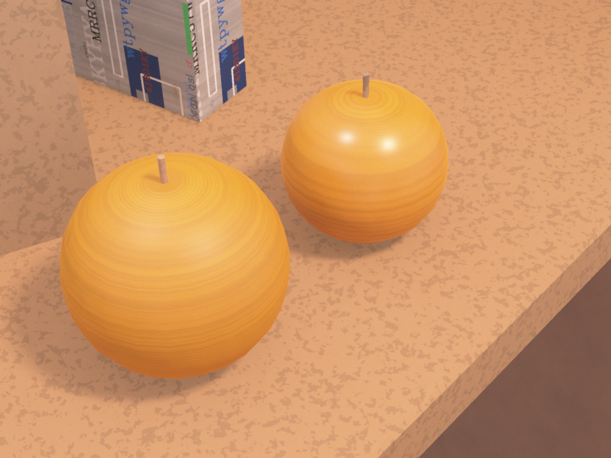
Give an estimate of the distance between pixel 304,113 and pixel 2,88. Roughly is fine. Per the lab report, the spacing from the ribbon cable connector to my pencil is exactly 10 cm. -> Roughly 12 cm.
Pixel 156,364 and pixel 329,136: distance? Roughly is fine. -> Approximately 11 cm.
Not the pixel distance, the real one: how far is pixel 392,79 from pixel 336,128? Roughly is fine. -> Around 14 cm, point to point.
